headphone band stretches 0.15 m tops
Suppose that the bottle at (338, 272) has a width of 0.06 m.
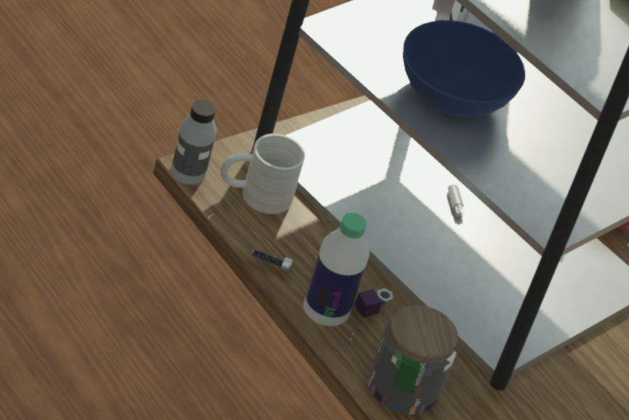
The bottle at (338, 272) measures 0.06 m across.
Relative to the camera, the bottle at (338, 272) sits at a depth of 2.52 m.
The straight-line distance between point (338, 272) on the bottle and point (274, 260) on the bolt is 0.14 m.
